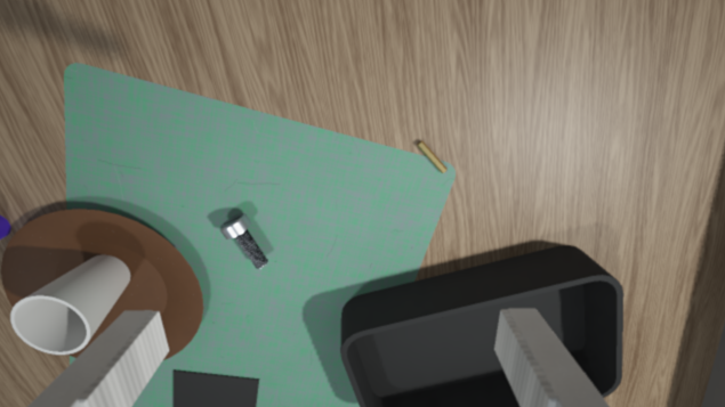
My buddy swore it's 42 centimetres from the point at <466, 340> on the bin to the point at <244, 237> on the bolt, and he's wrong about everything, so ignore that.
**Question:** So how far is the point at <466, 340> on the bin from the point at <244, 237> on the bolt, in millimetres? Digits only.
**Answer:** 304

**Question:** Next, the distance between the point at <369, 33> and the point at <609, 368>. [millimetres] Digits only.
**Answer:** 463

